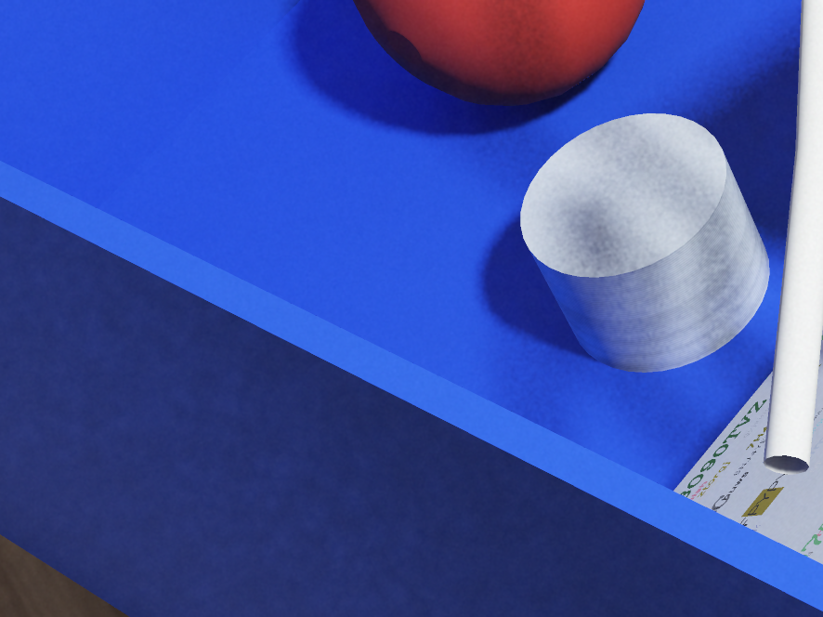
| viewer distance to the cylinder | 505 mm |
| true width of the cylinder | 40 mm |
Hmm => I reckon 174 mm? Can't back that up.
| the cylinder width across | 40 mm |
